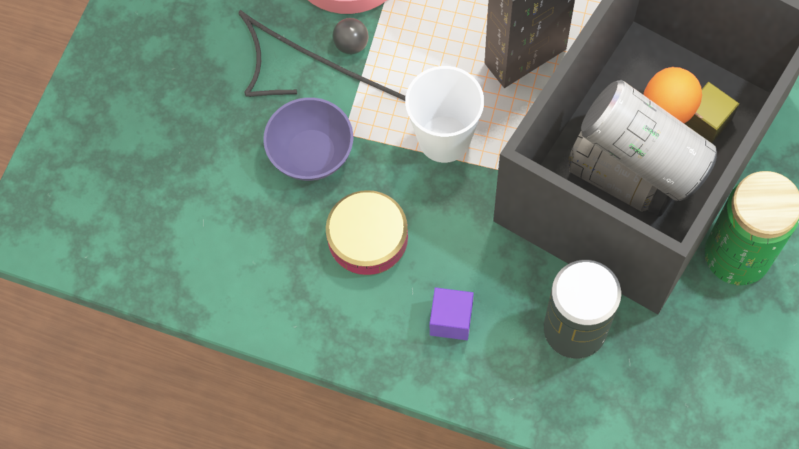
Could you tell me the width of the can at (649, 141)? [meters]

0.06 metres

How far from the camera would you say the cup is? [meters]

1.49 metres

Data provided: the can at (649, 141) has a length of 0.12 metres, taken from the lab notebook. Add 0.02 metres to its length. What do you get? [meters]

0.14 metres

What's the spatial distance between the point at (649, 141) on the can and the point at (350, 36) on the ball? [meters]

0.34 metres

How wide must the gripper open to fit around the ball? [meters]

0.04 metres

